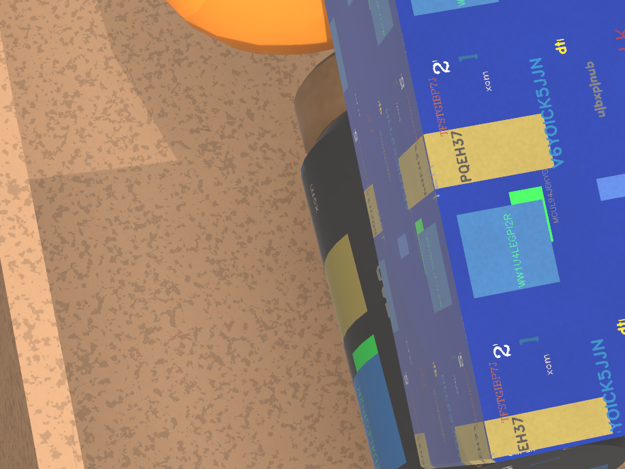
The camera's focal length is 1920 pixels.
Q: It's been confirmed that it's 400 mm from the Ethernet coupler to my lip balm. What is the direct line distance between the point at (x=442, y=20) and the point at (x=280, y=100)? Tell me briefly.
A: The distance is about 157 mm.
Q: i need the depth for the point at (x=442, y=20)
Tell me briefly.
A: I'd say 338 mm.
